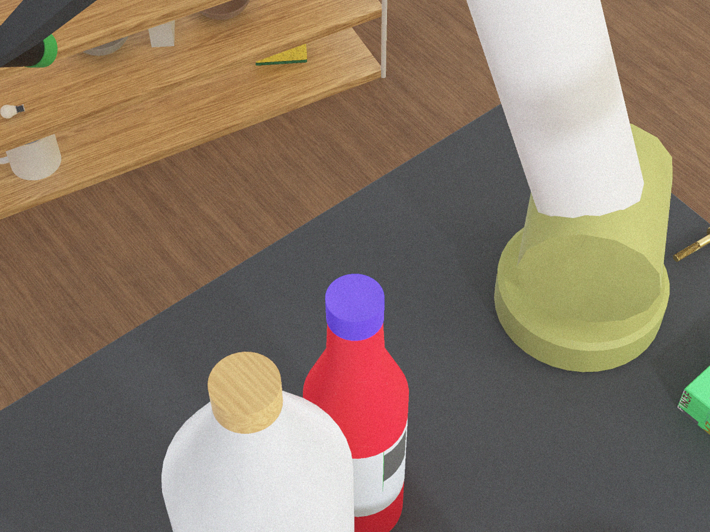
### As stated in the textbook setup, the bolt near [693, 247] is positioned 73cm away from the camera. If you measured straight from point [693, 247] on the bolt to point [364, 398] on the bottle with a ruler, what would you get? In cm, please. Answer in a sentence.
I get 28.4cm.

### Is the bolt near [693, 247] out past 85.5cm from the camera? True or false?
False

